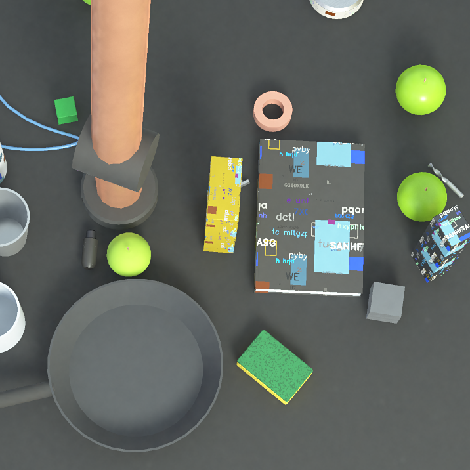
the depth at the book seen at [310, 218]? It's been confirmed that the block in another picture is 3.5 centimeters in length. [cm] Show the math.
Physical span ≈ 22.5 cm
Endpoints: (308, 294), (313, 141)
Span in the image = √((313 - 308)² + (294 - 141)²) = 153 px
Focal length ≈ 1540 px
Distance = focal length · physical span / span in the image = 1540 · 22.5 / 153 = 226.5 cm
